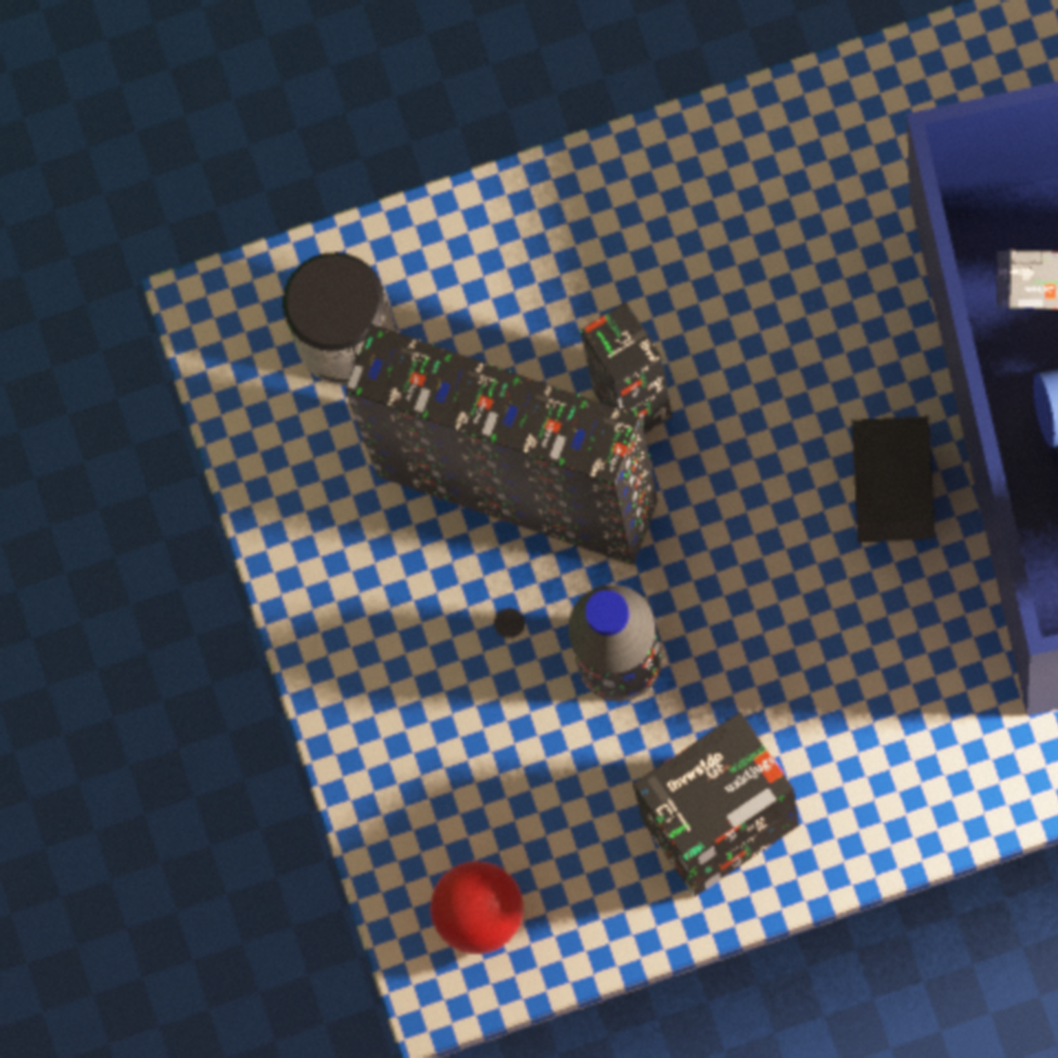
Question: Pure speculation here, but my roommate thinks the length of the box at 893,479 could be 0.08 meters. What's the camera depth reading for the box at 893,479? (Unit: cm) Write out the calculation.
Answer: Actual span ≈ 8.6 cm
Edge pixels: (890, 420), (896, 538)
Span in pixels = √((896 - 890)² + (538 - 420)²) = 118 px
Focal length ≈ 6560 px
Distance from the camera = focal length × actual span / span in pixels = 6560 × 8.6 / 118 = 478.1 cm
